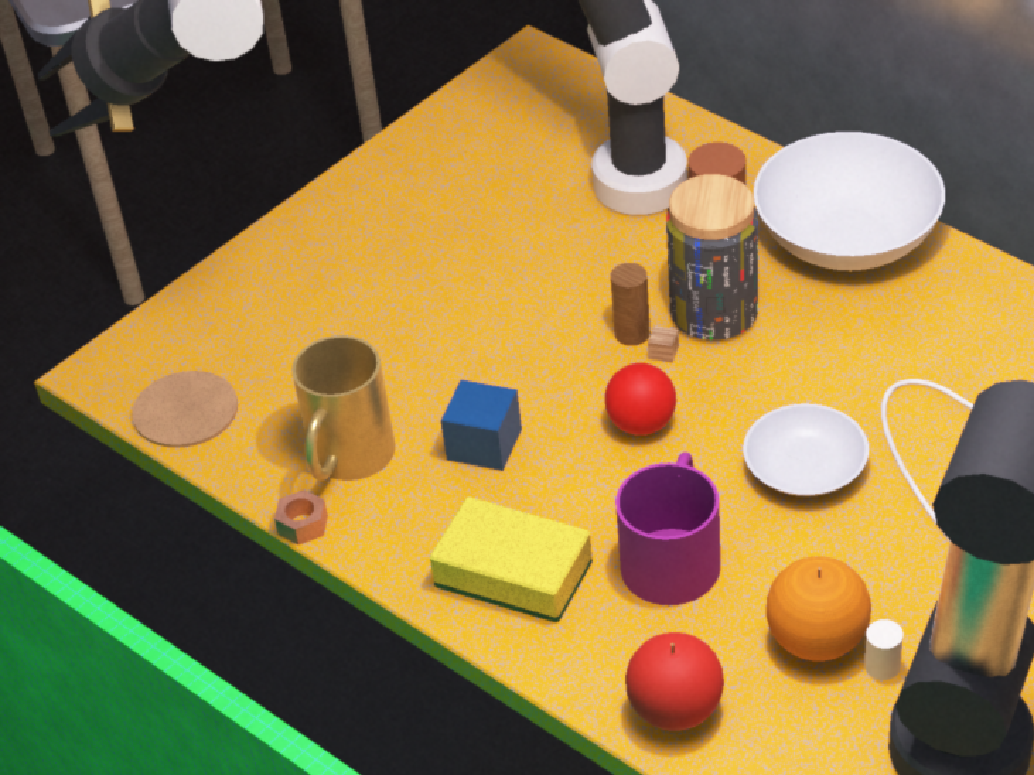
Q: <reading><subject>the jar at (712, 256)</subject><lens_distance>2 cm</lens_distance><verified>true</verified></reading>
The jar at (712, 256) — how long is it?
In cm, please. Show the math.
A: 2 cm can't be right, so I'll go by the picture.
Distance from the camera ≈ 197.9 cm
Edges: (712, 174), (712, 340)
Span in the image = 340 - 174 = 166 px
Focal length ≈ 2240 px
Physical span = distance from the camera × span in the image / focal length = 197.9 × 166 / 2240 = 14.7 cm
